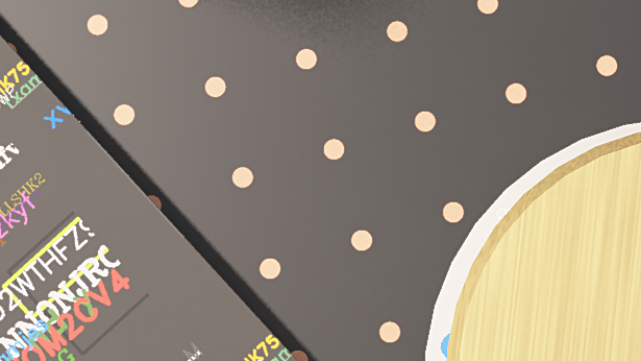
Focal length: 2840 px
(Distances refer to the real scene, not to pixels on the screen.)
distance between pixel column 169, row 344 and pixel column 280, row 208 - 3.7 centimeters
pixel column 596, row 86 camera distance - 58.2 centimeters
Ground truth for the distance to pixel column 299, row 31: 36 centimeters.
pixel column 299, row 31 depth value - 36 centimeters
